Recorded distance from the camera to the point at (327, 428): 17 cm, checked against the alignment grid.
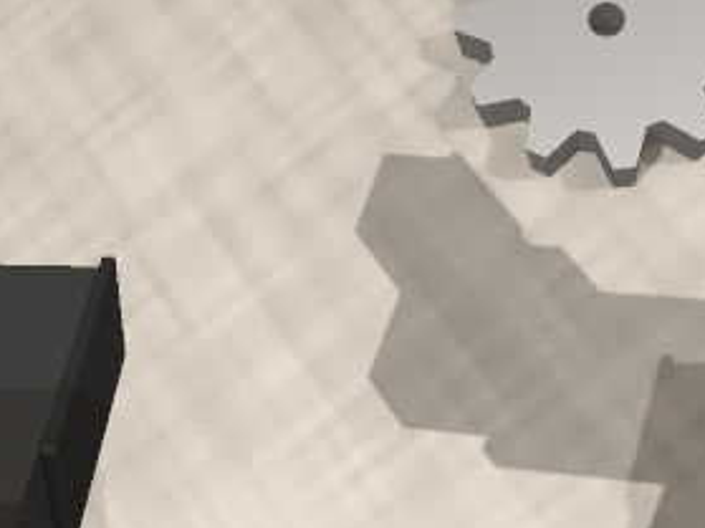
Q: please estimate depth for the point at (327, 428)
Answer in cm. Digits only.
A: 17
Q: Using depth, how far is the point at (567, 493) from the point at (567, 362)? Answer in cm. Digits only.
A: 1.8
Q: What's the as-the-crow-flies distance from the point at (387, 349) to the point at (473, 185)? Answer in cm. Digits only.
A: 2.7
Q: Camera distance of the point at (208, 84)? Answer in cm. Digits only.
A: 18.3
